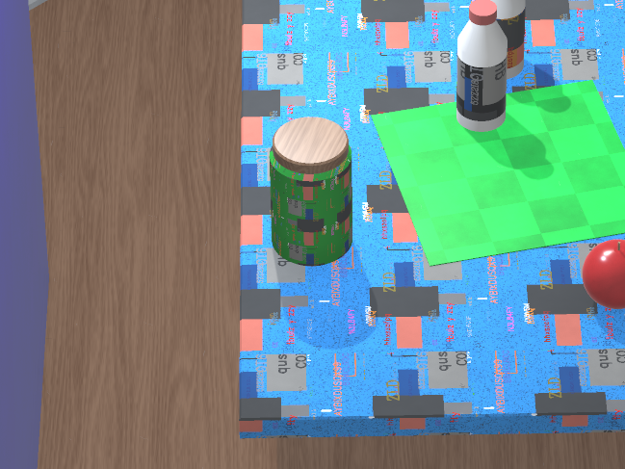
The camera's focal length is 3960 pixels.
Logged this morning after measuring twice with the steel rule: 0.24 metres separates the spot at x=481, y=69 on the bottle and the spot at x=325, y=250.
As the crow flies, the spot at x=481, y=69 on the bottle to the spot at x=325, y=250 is 0.24 metres.
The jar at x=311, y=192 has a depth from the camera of 3.45 metres.
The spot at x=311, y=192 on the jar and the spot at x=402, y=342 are 0.15 metres apart.
